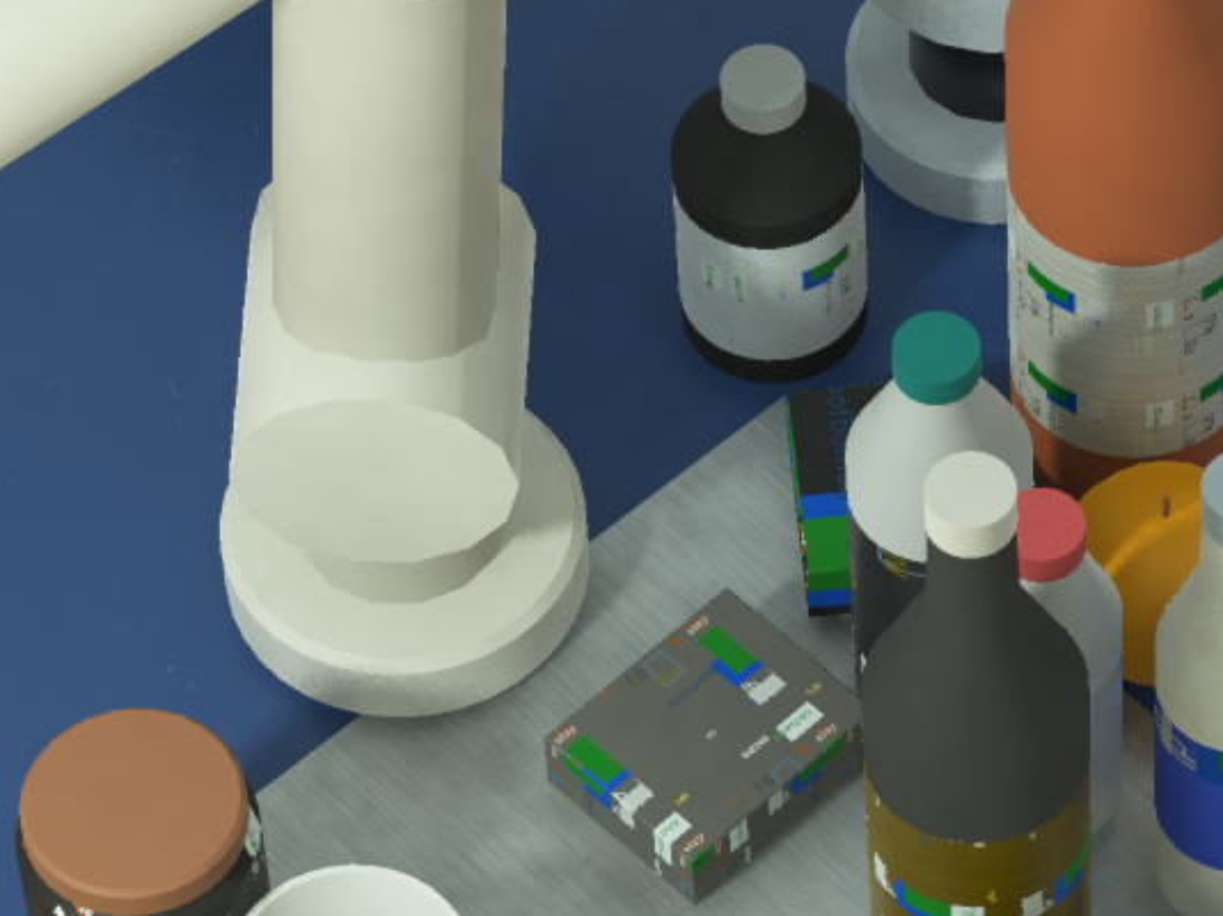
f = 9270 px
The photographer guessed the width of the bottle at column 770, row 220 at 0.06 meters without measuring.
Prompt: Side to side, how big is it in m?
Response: It's about 0.07 meters across.

